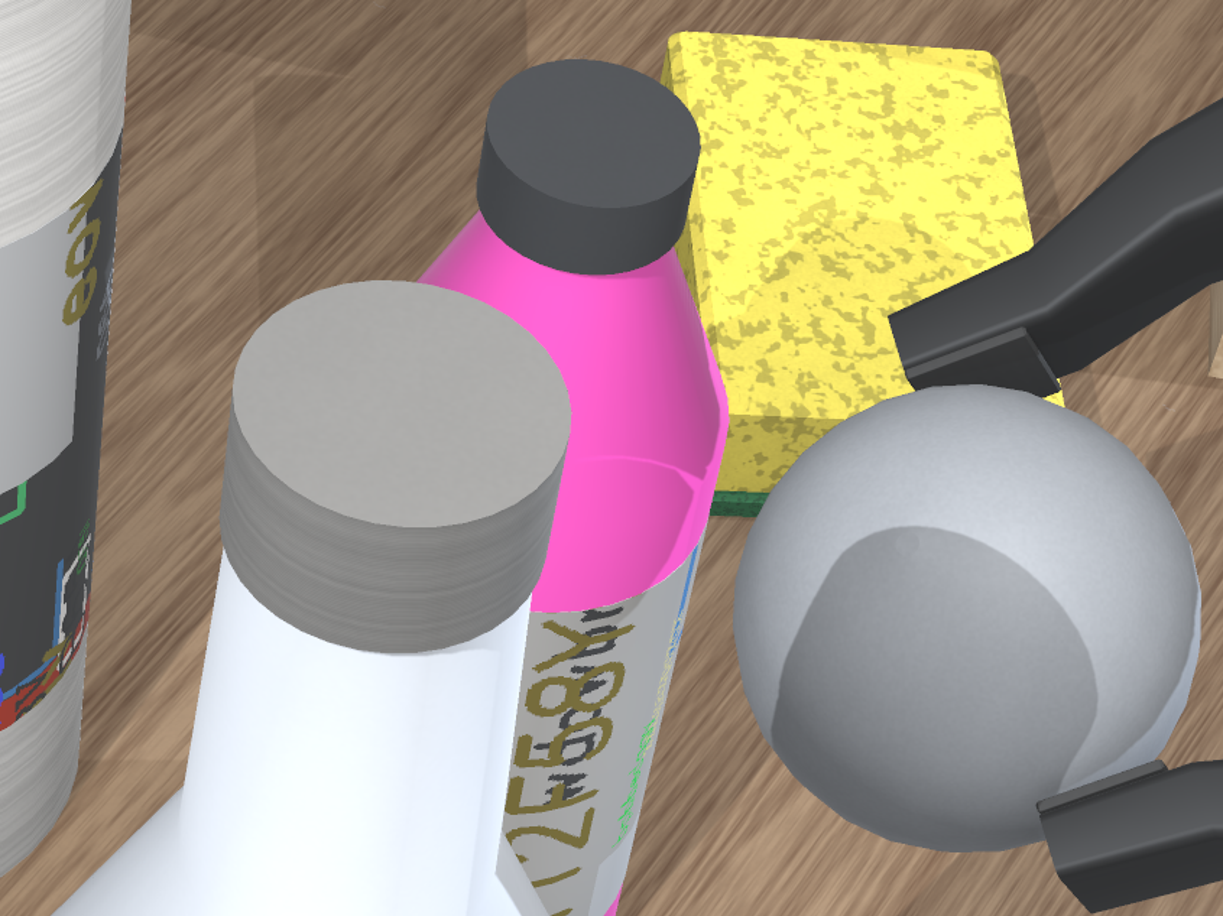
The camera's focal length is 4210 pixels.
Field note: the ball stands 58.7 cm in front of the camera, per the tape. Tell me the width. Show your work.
Distance from the camera ≈ 58.7 cm (from the question)
Edges: (778, 753), (1151, 476)
Apparent size = √((1151 − 778)² + (753 − 476)²) = 465 px
Physical size = distance from the camera × apparent size / focal length = 58.7 × 465 / 4210 = 6.5 cm
